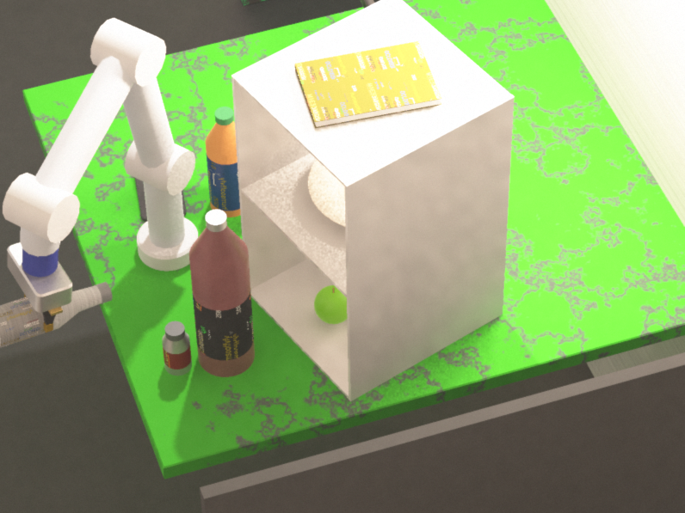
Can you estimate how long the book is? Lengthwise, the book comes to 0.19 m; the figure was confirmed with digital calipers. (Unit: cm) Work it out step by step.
Real size ≈ 19.0 cm (your figure)
There's nothing to calculate: the length is 19.0 cm.
